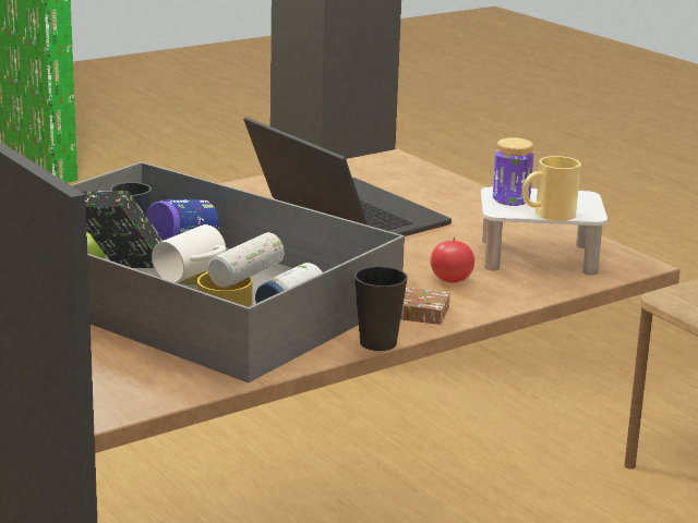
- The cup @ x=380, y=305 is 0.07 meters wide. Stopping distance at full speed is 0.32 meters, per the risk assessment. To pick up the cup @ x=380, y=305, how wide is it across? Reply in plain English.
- That's given as 0.07 meters.
